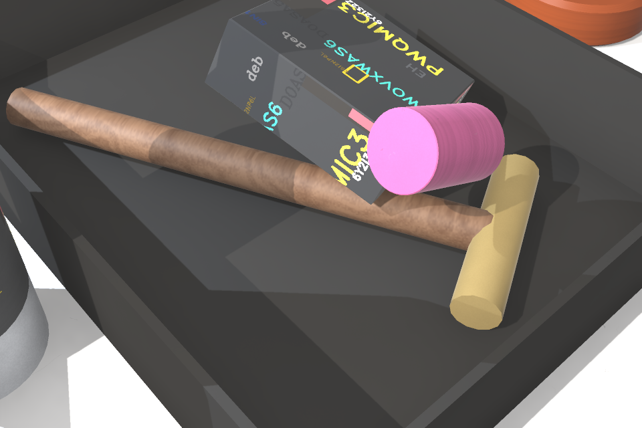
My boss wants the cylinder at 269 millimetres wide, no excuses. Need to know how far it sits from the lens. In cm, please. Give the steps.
Physical span ≈ 3.9 cm
Endpoints: (433, 105), (438, 188)
Span in the image = √((438 - 433)² + (188 - 105)²) = 83 px
Focal length ≈ 790 px
Distance from the camera = focal length × physical span / span in the image = 790 × 3.9 / 83 = 37.1 cm
